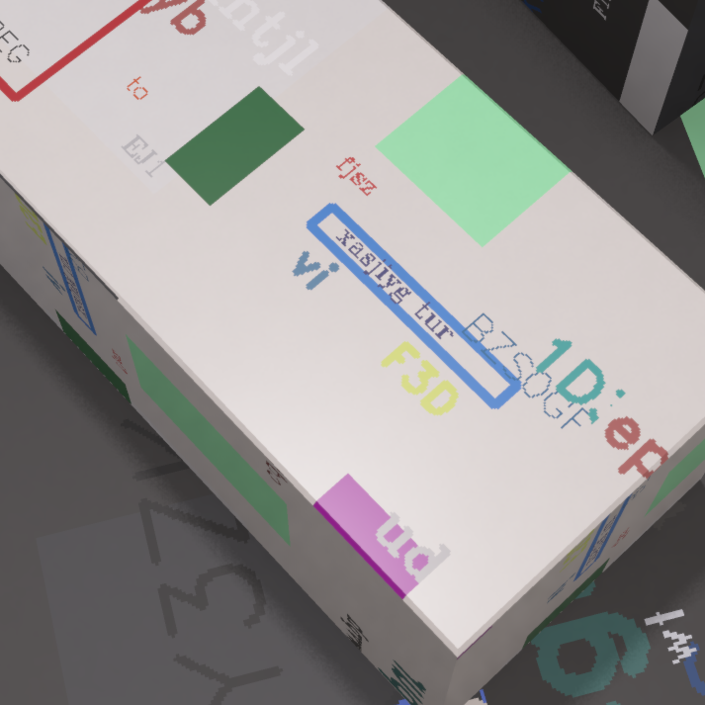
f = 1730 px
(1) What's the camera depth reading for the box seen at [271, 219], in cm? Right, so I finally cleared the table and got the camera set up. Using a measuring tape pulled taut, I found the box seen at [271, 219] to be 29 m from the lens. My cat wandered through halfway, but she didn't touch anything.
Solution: Roughly 29.1 cm. The 29 m figure must have the wrong number or unit.
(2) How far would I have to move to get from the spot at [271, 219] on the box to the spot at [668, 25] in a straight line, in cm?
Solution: 9.8 cm
